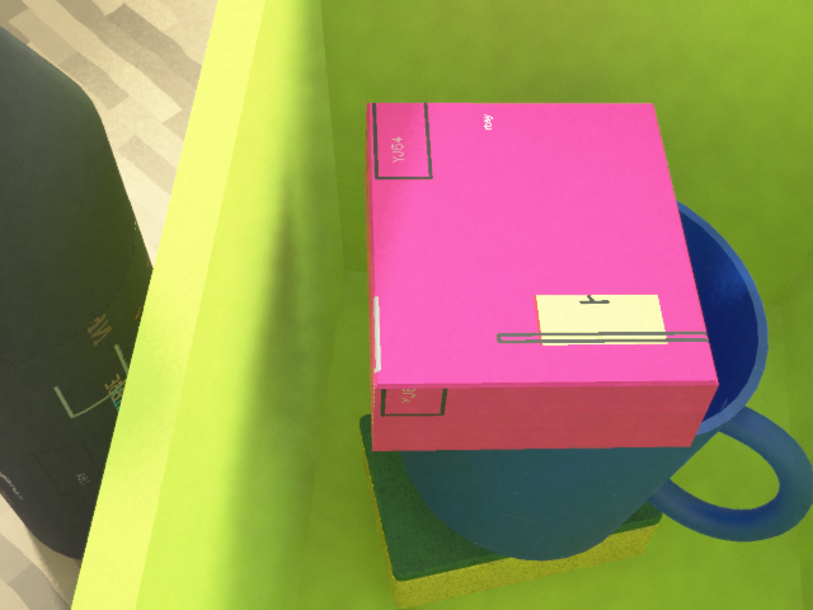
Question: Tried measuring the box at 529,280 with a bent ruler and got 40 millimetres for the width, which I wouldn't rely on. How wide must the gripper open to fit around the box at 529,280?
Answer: 78 millimetres

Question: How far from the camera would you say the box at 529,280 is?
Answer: 285 millimetres

